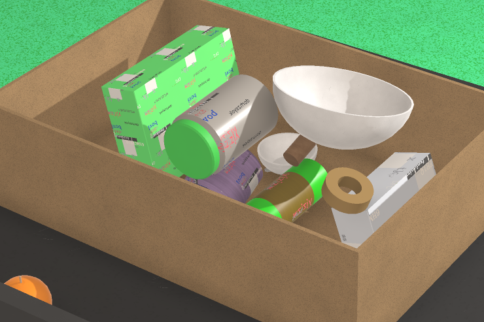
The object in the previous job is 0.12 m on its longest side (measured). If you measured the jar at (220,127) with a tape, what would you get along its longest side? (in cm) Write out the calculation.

Distance ~ 187.9 cm
Opposite edges: (172, 163), (269, 91)
Apparent size = sqrt((269 - 172)**2 + (163 - 91)**2) = 121 px
Focal length ~ 1430 px
Actual size = distance * apparent size / focal length = 187.9 * 121 / 1430 = 15.9 cm
